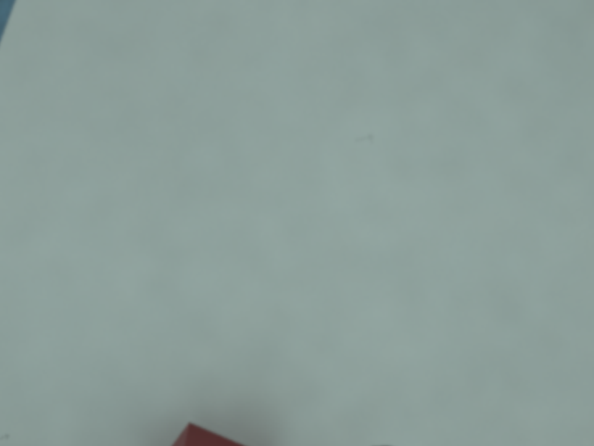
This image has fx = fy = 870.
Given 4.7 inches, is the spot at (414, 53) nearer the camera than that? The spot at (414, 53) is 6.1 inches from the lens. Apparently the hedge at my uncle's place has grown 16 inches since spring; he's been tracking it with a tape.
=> no
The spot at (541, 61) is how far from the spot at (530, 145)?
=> roughly 0.7 inches
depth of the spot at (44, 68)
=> roughly 6.3 inches
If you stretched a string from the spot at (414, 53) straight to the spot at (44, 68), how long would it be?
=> roughly 2.7 inches
